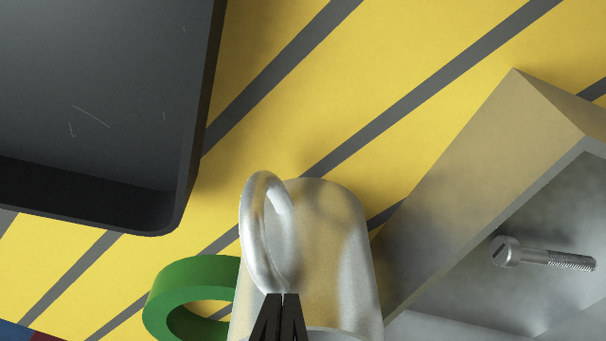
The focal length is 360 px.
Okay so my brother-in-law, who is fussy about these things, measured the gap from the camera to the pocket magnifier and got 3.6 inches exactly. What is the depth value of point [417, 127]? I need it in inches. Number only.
6.9

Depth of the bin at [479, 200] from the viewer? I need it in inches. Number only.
5.9

